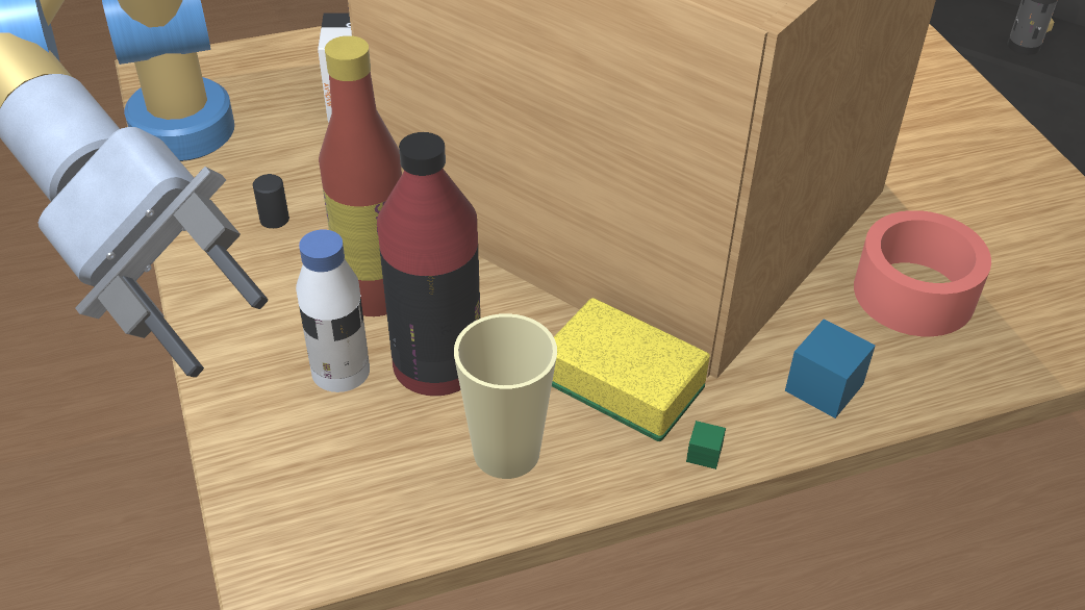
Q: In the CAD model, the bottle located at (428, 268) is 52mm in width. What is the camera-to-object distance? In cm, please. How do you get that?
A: True span ≈ 5.2 cm (your figure)
Endpoints: (382, 268), (478, 259)
Span in the image = √((478 - 382)² + (268 - 259)²) = 96 px
Focal length ≈ 1220 px
Depth = focal length · true span / span in the image = 1220 · 5.2 / 96 = 66.1 cm
